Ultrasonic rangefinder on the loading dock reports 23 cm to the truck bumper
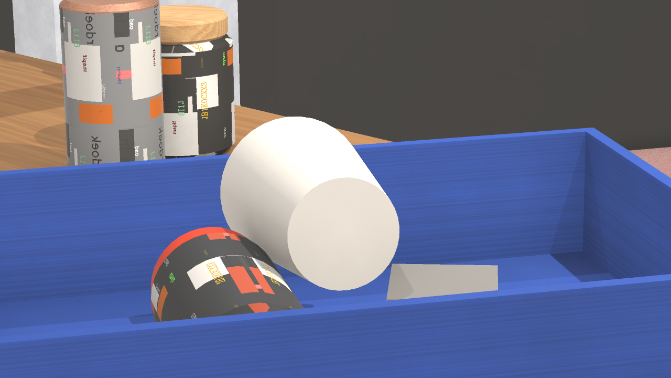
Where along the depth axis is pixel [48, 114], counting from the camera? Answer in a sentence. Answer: Pixel [48, 114] sits 142.3 cm from the camera.
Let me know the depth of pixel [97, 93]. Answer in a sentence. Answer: The range from the camera to pixel [97, 93] is 121.1 cm.
